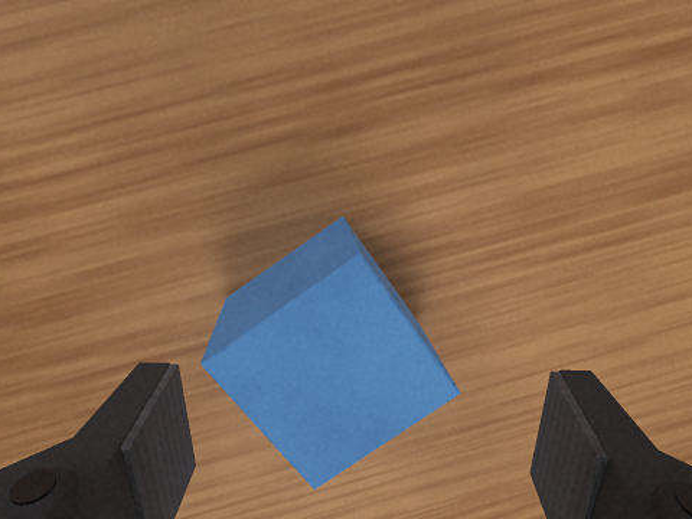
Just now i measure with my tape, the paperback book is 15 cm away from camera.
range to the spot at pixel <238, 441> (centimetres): 18.2
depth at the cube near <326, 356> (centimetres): 12.3
